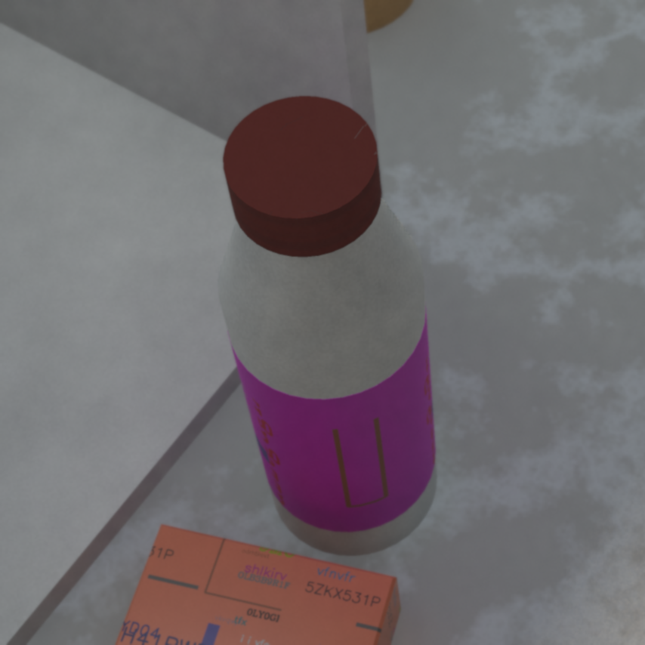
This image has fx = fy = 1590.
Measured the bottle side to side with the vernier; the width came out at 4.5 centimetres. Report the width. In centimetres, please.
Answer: 4.5 centimetres.
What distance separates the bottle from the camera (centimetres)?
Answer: 34.4 centimetres.
